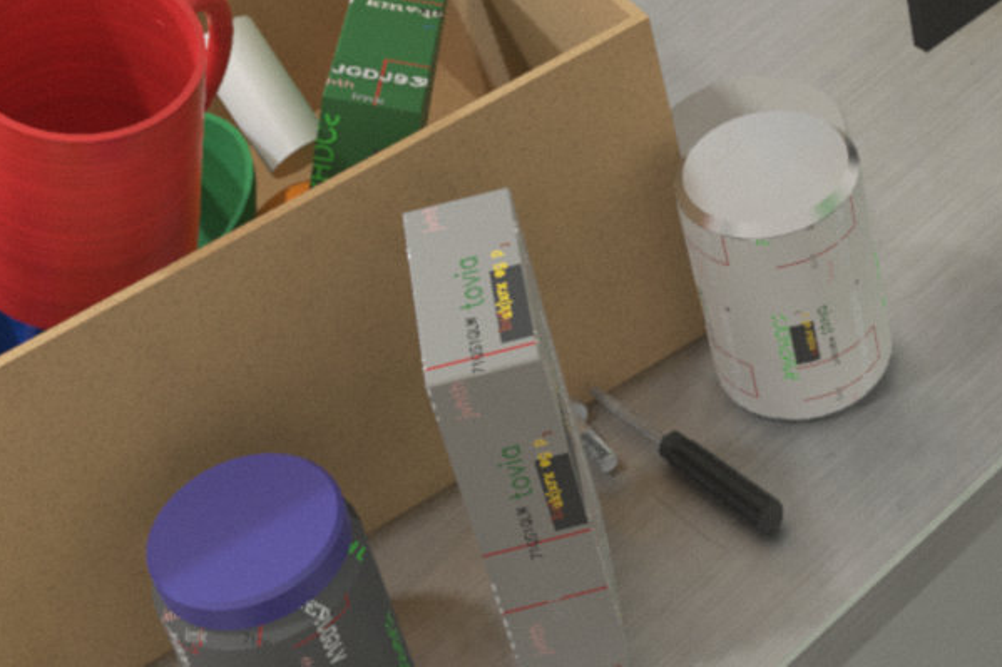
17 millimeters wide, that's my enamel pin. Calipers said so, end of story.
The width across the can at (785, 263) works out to 72 millimeters.
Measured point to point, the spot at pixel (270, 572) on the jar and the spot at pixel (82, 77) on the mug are 223 millimeters apart.
